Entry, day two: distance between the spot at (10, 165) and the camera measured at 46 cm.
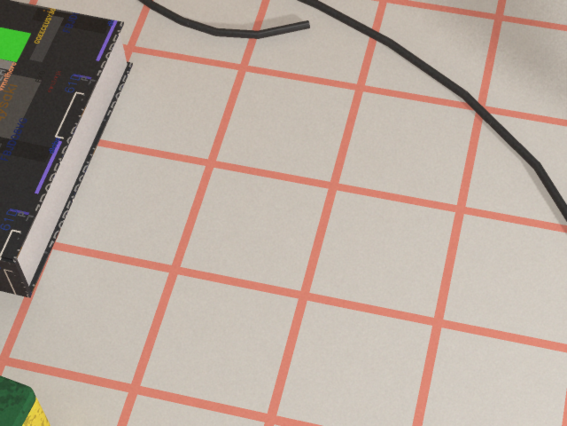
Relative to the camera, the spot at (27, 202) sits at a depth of 45 cm.
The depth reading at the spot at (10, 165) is 46 cm.
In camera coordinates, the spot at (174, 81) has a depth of 51.4 cm.
